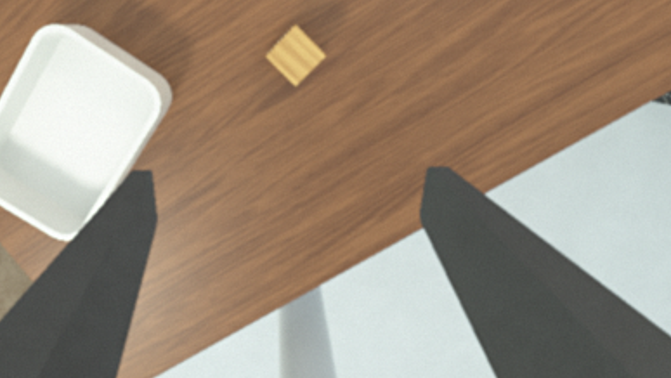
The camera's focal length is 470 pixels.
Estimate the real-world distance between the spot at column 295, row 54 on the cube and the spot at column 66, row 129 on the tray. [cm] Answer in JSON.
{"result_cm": 24}
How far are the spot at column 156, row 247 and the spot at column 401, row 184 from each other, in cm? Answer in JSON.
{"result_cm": 26}
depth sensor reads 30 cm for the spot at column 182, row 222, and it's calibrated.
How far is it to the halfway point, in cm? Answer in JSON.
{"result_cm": 15}
